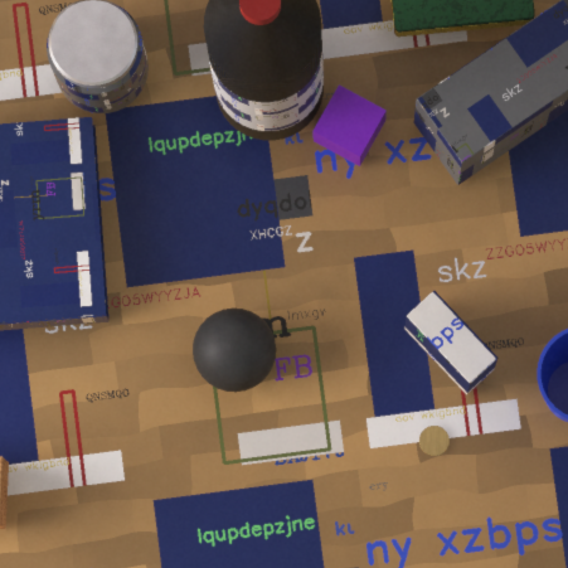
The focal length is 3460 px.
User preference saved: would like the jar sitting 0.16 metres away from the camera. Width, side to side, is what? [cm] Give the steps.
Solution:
Depth ≈ 271.0 cm
Edges: (54, 72), (141, 38)
Span in the image = √((141 − 54)² + (72 − 38)²) = 93 px
Physical span = depth × span in the image ÷ focal length = 271.0 × 93 ÷ 3460 = 7.3 cm
